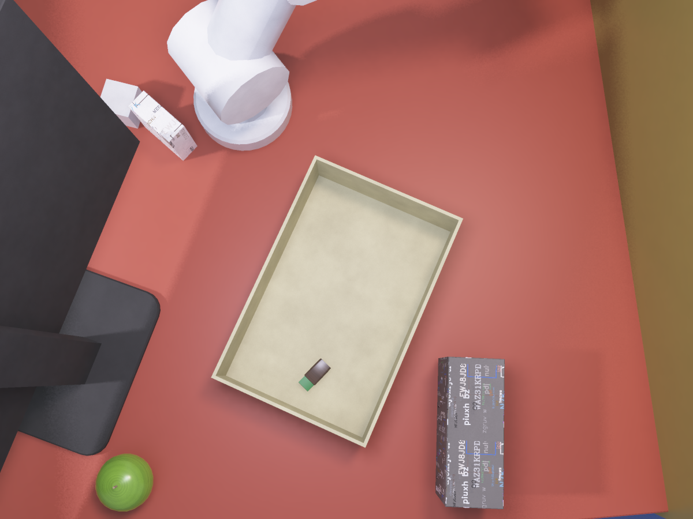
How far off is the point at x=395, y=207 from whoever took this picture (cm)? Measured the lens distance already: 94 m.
Roughly 93.9 cm. The 94 m figure must have the wrong number or unit.
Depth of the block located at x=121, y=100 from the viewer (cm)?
92.4 cm
